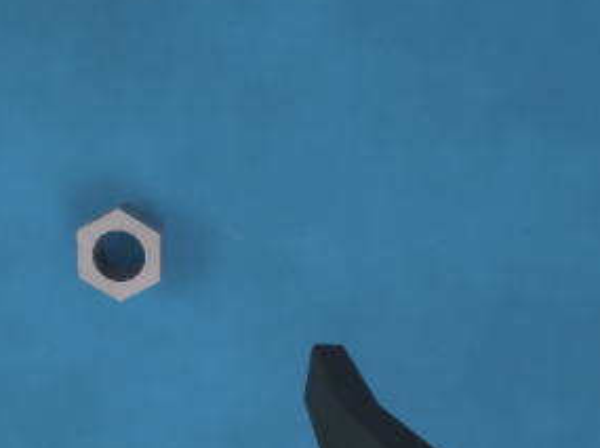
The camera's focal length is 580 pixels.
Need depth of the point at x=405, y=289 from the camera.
The camera is separated from the point at x=405, y=289 by 24.7 cm.
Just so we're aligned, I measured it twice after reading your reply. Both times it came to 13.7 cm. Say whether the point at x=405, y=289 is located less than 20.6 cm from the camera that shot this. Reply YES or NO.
YES
